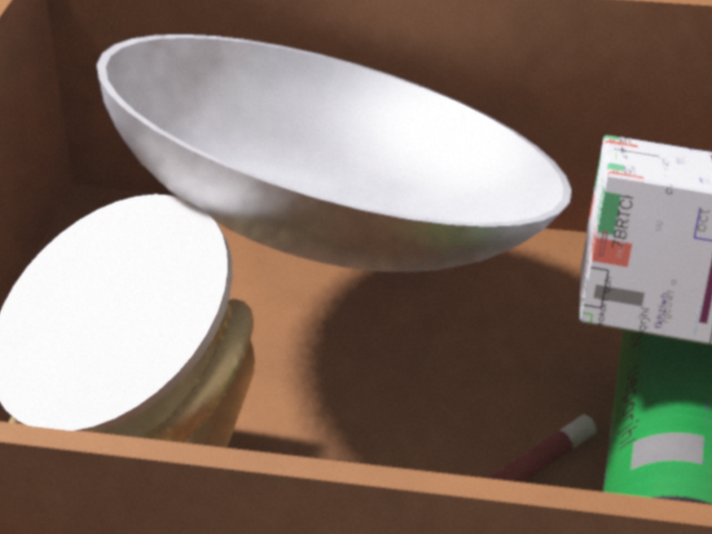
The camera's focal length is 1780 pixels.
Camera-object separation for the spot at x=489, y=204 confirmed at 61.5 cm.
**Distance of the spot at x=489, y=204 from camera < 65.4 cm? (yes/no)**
Yes.

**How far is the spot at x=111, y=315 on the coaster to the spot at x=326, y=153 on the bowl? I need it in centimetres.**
13.9

